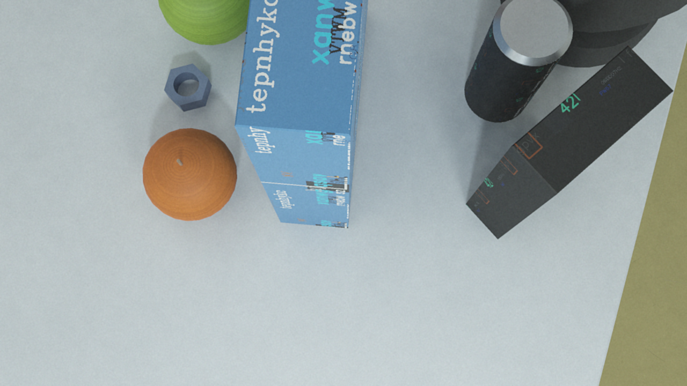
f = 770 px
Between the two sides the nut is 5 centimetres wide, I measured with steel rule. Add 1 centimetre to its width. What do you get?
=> That comes to 6 centimetres.
